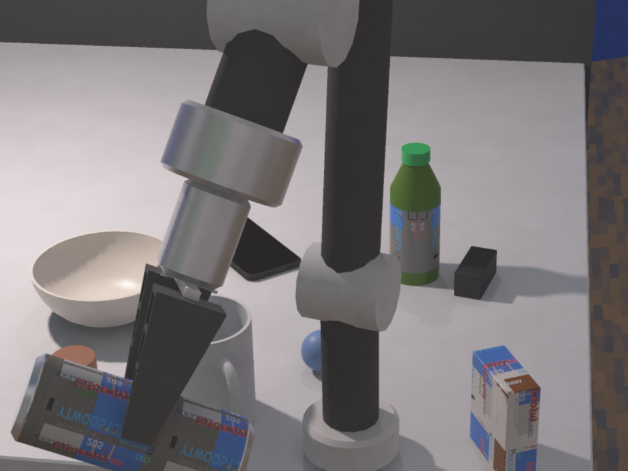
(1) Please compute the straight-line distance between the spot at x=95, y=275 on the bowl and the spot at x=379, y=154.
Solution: Approximately 49.2 centimetres.
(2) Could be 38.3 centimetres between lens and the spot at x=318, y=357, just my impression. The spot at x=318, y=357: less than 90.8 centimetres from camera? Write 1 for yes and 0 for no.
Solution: 0
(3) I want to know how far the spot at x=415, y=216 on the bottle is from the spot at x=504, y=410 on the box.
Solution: Approximately 33.8 centimetres.
